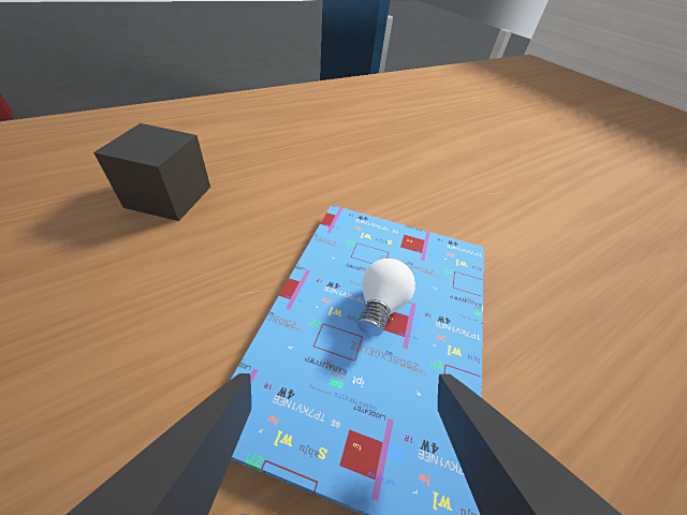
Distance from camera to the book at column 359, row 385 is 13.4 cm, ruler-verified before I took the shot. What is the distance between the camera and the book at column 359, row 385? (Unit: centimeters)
13.4
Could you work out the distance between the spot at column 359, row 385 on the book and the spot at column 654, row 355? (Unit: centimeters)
16.3
